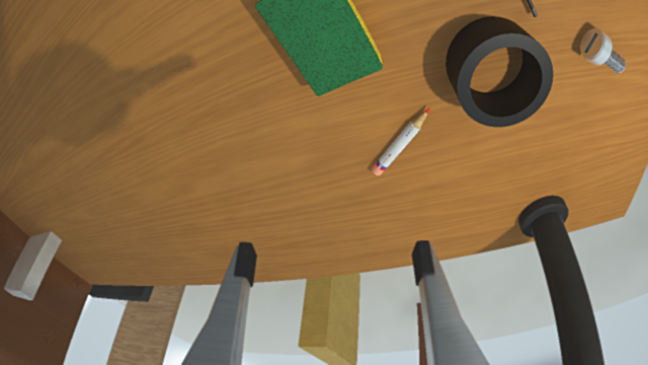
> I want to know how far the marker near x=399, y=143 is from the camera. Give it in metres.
0.365 m.
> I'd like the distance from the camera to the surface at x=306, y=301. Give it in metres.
1.727 m.
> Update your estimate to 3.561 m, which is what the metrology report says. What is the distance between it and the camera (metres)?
3.561 m.
